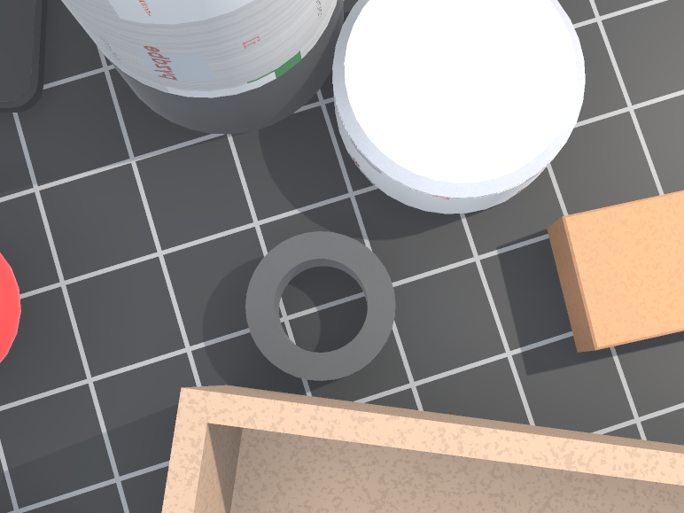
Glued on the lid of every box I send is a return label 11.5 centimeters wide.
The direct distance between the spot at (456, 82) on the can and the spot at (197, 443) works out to 14.2 centimeters.
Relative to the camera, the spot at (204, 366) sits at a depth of 29.5 centimeters.
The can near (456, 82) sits 27.2 centimeters from the camera.
